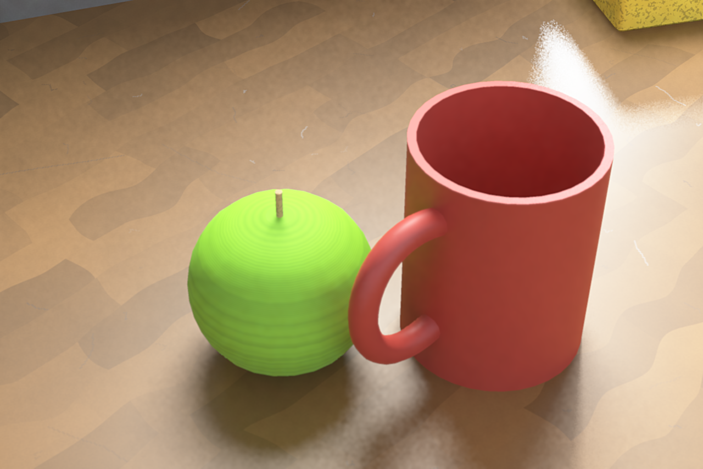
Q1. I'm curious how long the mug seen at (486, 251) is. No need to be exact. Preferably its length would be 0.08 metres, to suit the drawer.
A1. about 0.11 metres

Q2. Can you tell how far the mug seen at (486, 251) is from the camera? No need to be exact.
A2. about 0.39 metres

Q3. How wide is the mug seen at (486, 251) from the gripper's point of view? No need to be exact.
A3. about 0.07 metres

